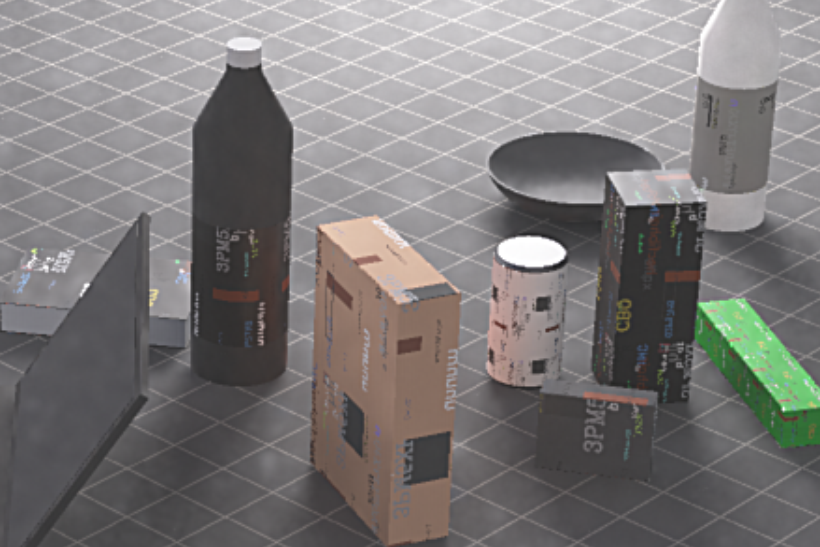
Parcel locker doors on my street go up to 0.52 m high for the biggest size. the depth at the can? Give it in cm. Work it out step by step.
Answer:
Physical span ≈ 6.5 cm
Endpoints: (489, 310), (564, 316)
Apparent span = √((564 - 489)² + (316 - 310)²) = 75 px
Focal length ≈ 3240 px
Distance = focal length · physical span / apparent span = 3240 · 6.5 / 75 = 280.8 cm
